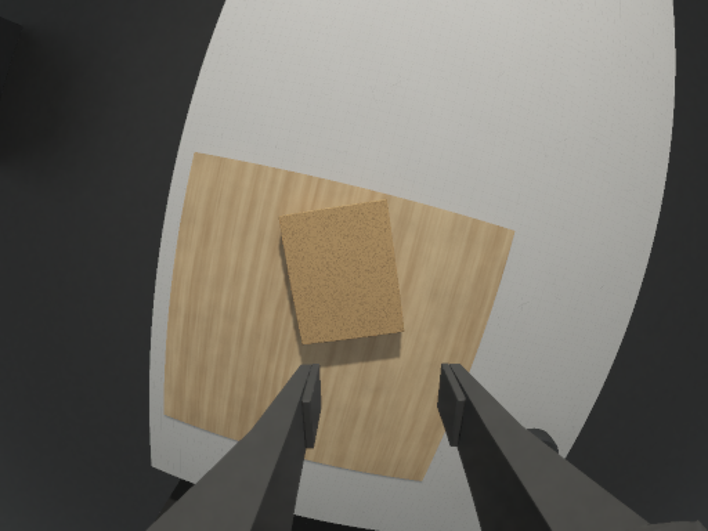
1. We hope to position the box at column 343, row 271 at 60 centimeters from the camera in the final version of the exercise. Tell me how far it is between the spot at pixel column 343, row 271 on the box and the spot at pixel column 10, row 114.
Approximately 209.6 centimeters.
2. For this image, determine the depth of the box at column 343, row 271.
Approximately 33.3 centimeters.
